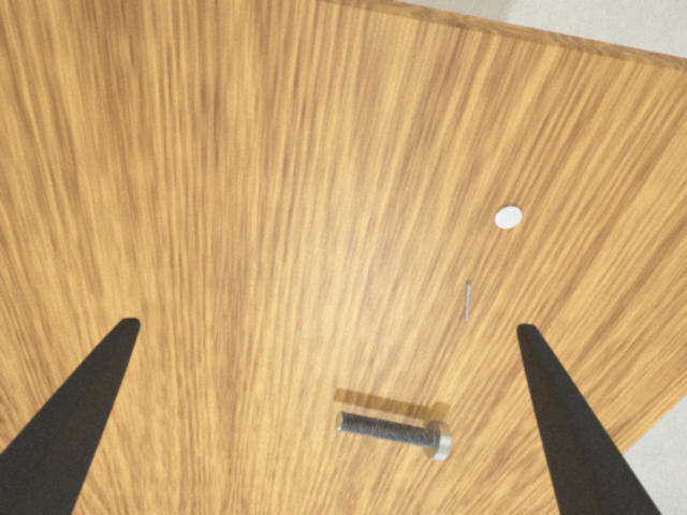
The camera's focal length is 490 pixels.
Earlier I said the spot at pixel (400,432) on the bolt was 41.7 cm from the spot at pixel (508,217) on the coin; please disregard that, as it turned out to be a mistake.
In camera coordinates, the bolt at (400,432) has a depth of 49.2 cm.
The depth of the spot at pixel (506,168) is 32.6 cm.
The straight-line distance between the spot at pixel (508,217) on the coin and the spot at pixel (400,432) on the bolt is 25.7 cm.
